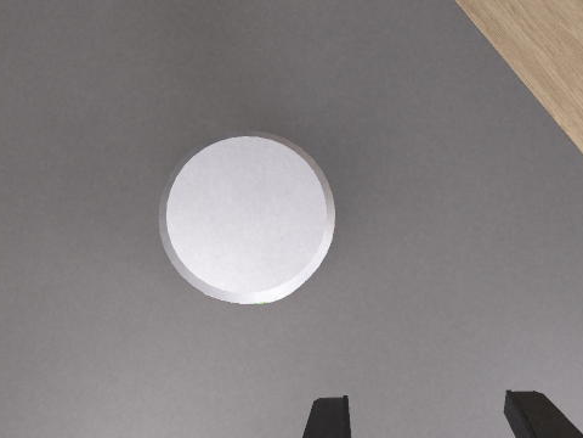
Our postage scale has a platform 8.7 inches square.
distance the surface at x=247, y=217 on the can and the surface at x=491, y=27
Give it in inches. Approximately 48.9 inches.
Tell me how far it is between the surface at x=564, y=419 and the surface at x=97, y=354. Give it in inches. Approximately 10.8 inches.
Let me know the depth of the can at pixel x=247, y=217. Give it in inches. Approximately 8.3 inches.
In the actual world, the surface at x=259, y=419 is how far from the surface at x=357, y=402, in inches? Approximately 2.4 inches.
